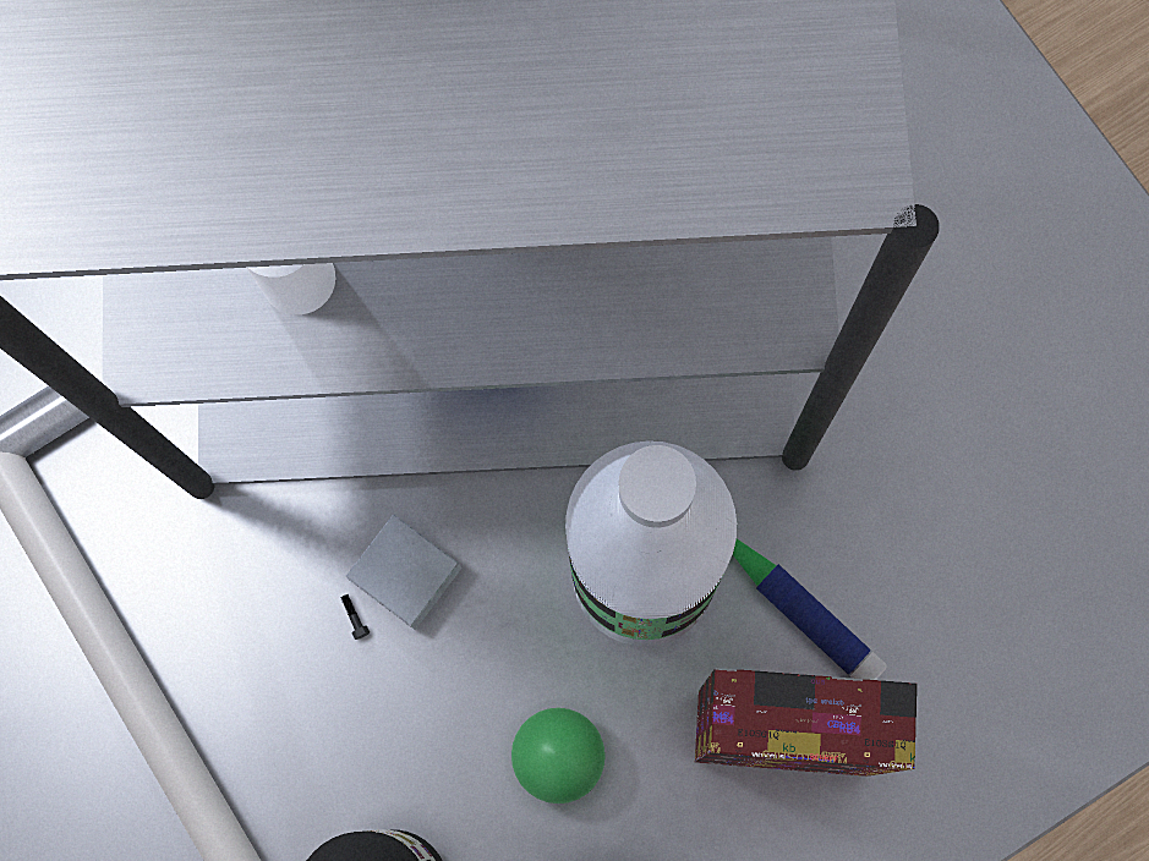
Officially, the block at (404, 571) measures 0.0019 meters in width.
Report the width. That 0.0019 meters doesn't fit this picture. I'd estimate 0.045 meters.
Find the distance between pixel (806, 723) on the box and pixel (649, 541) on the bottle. 0.128 meters
